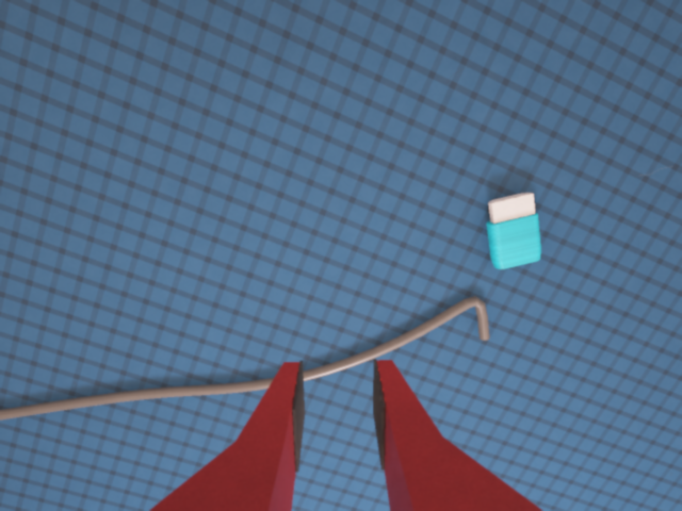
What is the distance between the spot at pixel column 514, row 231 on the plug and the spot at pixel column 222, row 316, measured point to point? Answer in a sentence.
That's roughly 17.9 cm.

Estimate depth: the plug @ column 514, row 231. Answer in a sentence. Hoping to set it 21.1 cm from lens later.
That's 21.9 cm.

